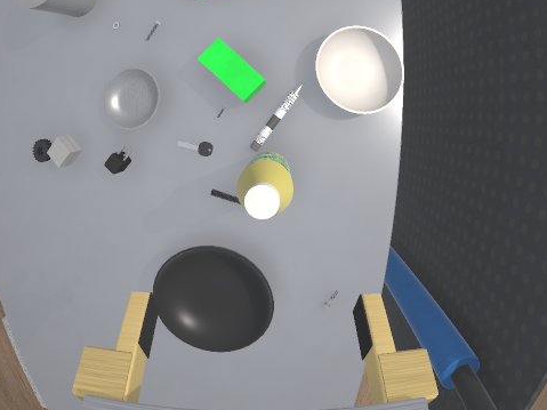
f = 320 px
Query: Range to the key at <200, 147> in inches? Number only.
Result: 17
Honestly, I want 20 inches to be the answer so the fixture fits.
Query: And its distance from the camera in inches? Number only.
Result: 17
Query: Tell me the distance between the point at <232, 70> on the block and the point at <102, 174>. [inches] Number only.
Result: 10
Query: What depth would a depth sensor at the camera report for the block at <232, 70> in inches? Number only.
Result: 14.5
